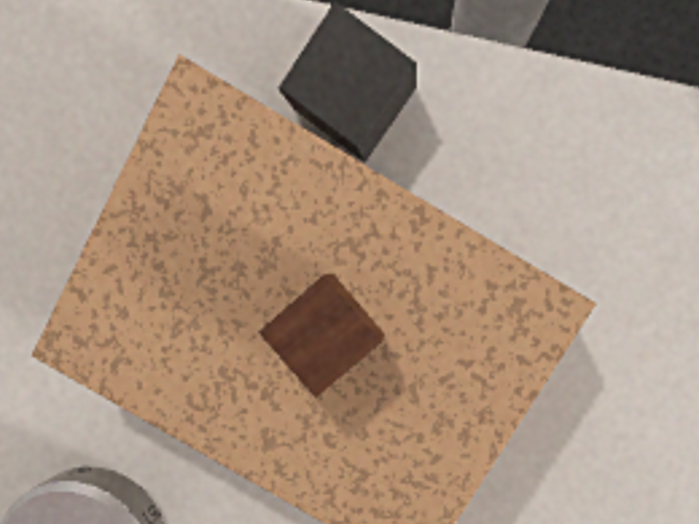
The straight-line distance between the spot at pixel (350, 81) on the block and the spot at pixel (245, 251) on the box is 9.1 cm.
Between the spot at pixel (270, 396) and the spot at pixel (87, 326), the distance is 8.8 cm.
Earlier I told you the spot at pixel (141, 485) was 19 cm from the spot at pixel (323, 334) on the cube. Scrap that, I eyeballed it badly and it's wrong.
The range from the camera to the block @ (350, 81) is 32.2 cm.
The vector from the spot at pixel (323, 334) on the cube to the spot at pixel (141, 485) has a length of 18.7 cm.
